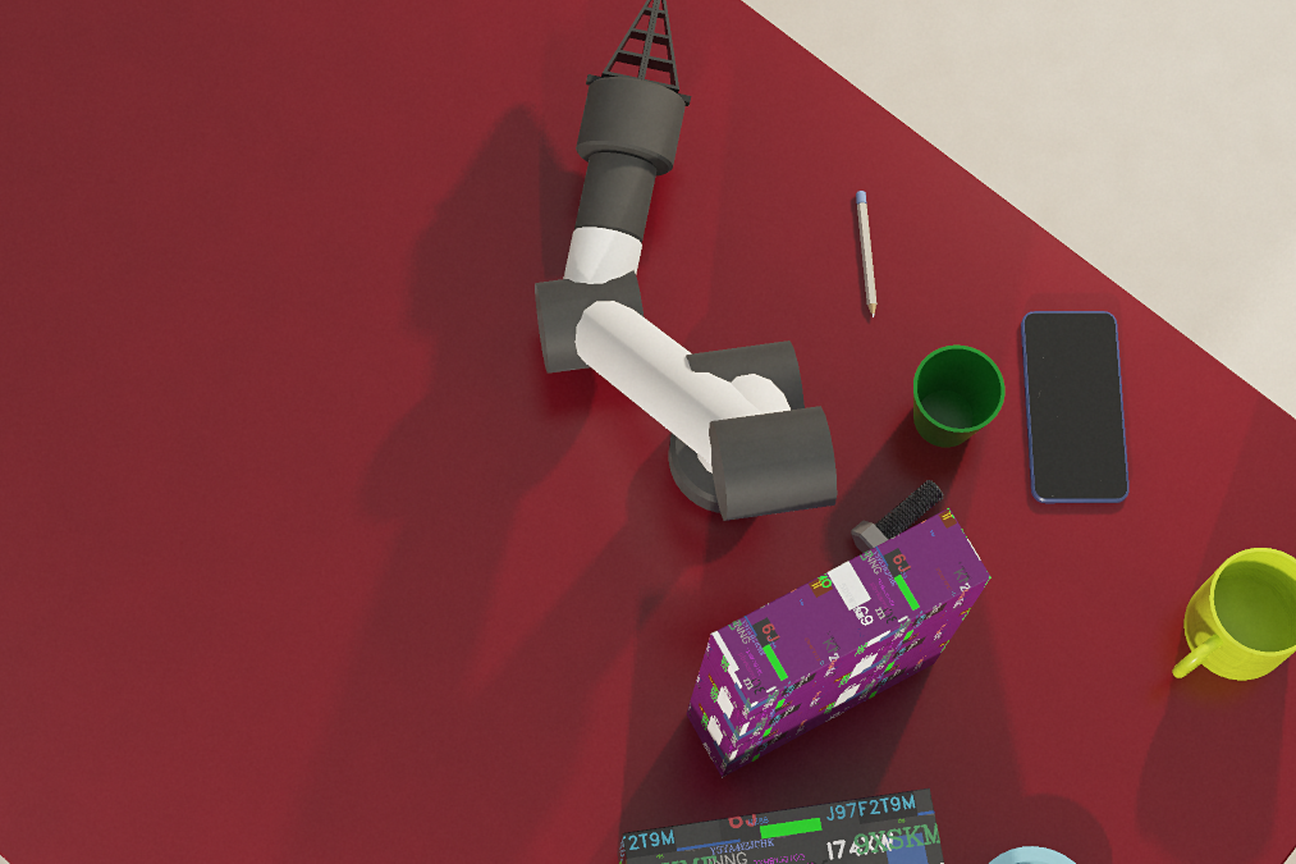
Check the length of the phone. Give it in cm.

16cm.

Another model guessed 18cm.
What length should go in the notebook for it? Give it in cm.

16cm.

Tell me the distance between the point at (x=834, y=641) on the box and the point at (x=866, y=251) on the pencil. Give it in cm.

48cm.

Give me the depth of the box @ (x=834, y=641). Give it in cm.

202cm.

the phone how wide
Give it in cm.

8cm.

